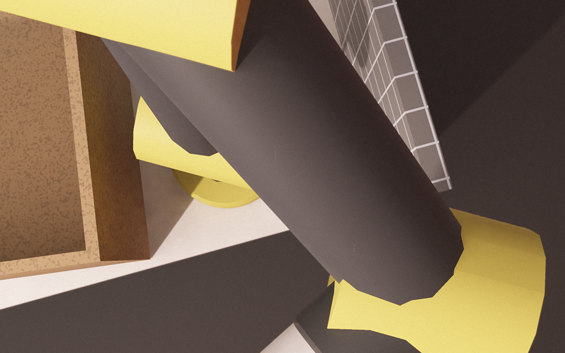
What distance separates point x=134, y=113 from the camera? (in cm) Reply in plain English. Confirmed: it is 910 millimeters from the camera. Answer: The depth is 91 centimetres.
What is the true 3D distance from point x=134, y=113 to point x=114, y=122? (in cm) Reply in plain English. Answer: 13 centimetres
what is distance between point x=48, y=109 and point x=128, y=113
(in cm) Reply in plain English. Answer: Straight line: 11.5 centimetres.
